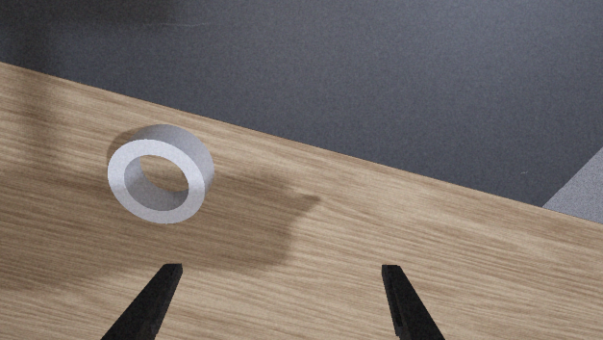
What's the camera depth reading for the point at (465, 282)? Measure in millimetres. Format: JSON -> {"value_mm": 237}
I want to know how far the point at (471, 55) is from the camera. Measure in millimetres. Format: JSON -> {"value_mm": 175}
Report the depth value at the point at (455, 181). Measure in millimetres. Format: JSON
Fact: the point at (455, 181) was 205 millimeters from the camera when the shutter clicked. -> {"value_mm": 205}
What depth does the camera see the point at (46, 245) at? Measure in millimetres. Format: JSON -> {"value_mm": 239}
